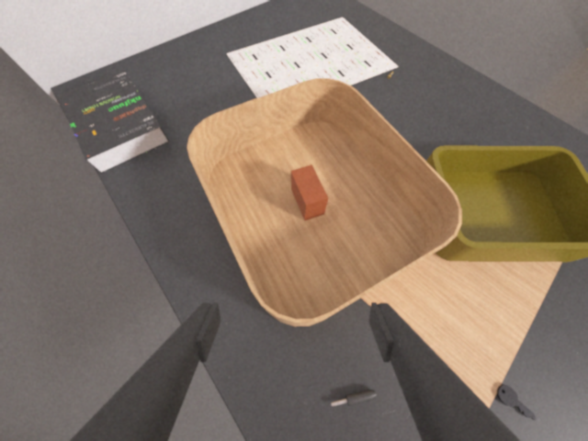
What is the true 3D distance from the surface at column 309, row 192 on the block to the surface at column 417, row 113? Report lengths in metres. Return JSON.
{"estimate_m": 0.296}
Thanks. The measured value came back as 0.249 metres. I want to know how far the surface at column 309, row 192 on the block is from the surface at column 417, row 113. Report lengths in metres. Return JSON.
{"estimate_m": 0.249}
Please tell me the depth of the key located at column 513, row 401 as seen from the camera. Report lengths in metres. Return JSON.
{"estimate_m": 0.225}
